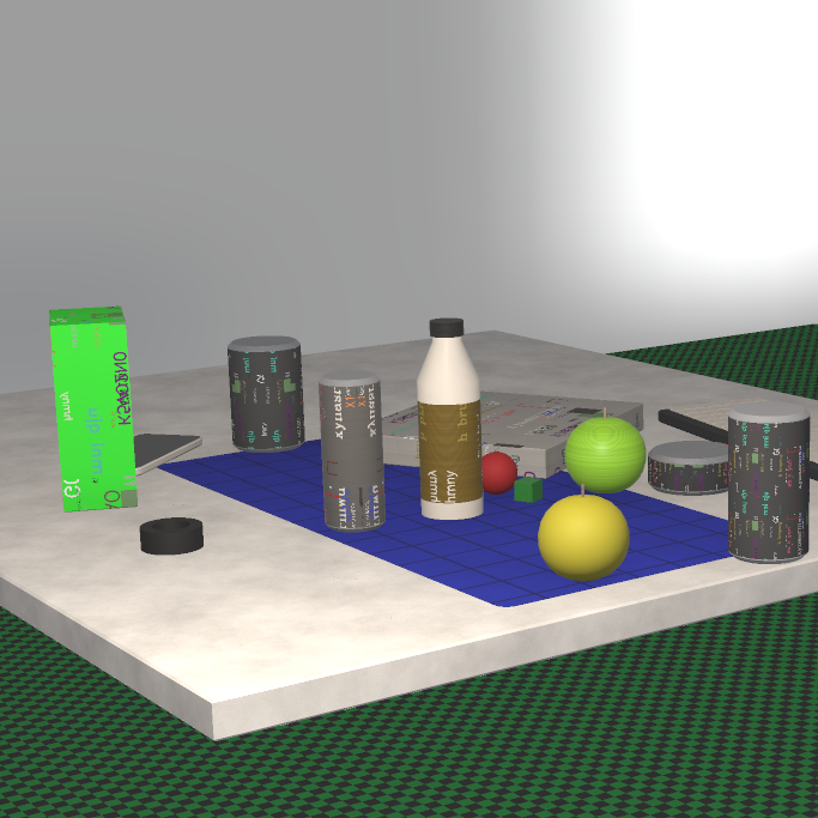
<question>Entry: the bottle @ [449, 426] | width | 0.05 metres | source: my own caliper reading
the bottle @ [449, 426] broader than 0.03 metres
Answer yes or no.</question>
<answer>yes</answer>
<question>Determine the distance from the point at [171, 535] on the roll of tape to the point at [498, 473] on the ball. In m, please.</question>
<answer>Straight line: 0.29 metres.</answer>
